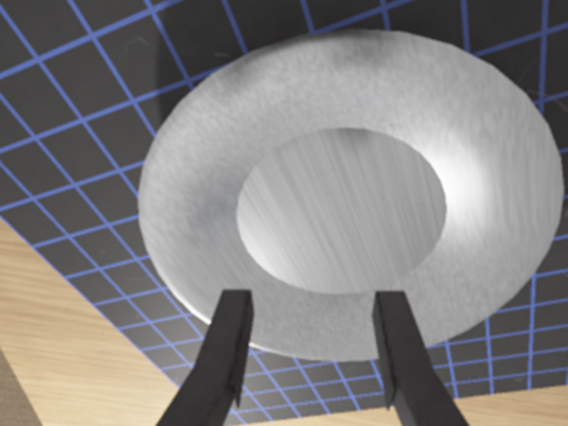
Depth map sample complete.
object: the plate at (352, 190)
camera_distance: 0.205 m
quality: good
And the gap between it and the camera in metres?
0.205 metres
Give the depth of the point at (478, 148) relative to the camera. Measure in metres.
0.172 metres
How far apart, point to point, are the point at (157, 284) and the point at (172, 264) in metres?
0.062 metres
